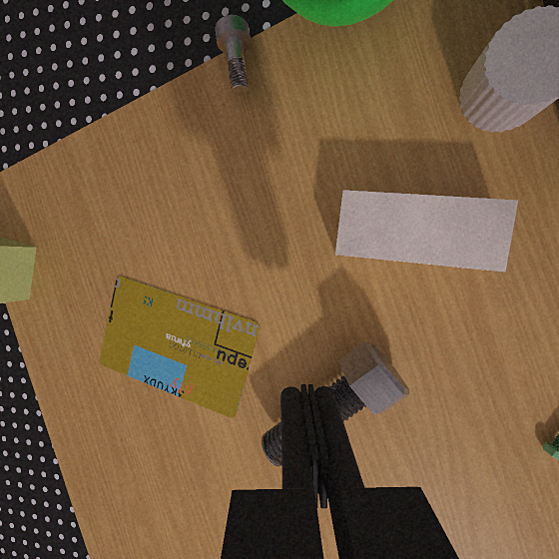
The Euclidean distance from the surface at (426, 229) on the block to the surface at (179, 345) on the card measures 13 cm.
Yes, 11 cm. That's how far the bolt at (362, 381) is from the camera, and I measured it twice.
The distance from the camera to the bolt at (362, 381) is 11 cm.
